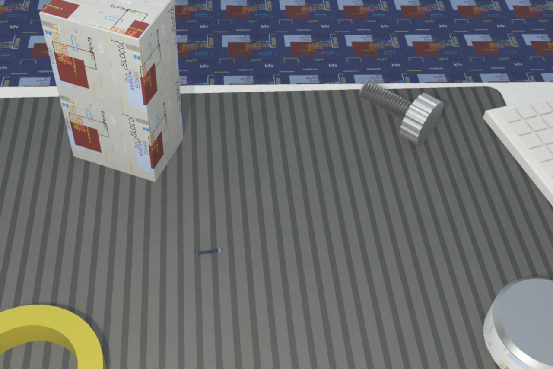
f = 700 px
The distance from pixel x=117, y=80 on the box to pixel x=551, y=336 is 393 millimeters.
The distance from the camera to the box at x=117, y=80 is 569 millimeters.
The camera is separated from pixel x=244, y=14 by 2083 millimeters.
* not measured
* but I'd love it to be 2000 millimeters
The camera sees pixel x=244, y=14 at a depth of 2083 millimeters.
